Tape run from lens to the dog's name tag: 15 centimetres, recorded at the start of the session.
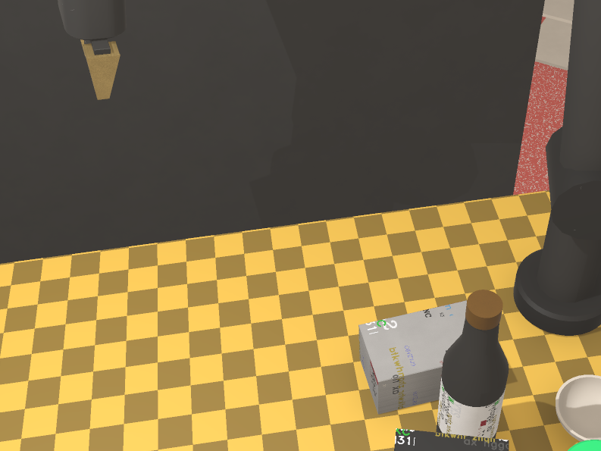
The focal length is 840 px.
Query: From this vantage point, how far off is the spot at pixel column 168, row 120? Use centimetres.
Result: 130.4 centimetres
